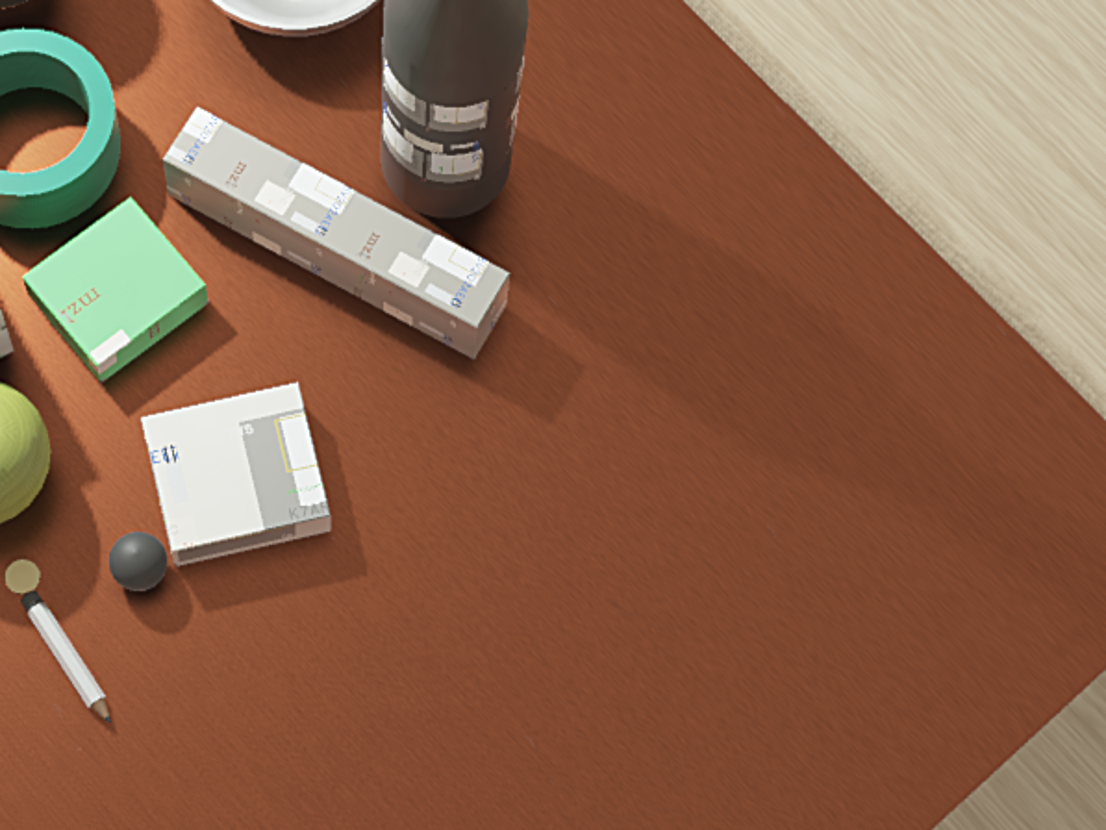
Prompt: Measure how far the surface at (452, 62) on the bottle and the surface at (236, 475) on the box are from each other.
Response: Approximately 0.26 m.

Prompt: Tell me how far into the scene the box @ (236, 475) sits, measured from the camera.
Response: Approximately 1.61 m.

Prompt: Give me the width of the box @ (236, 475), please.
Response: Approximately 0.09 m.

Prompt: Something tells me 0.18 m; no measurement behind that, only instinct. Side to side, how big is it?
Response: Approximately 0.09 m.

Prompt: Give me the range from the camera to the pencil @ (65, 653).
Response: Approximately 1.6 m.

